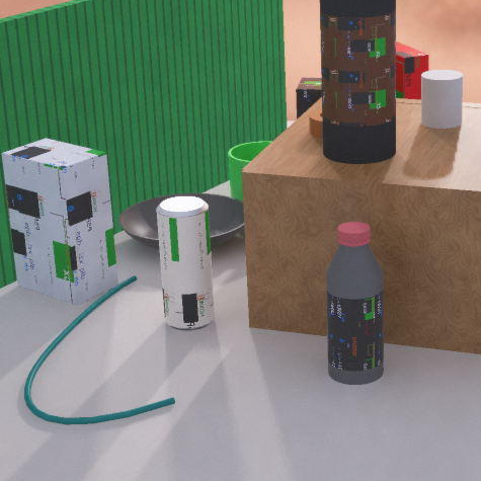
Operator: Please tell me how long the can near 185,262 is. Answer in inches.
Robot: 5.5 inches
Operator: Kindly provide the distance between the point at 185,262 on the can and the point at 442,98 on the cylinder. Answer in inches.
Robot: 13.2 inches
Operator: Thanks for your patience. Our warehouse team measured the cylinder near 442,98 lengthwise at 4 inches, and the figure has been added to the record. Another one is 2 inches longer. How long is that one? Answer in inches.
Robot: 6 inches
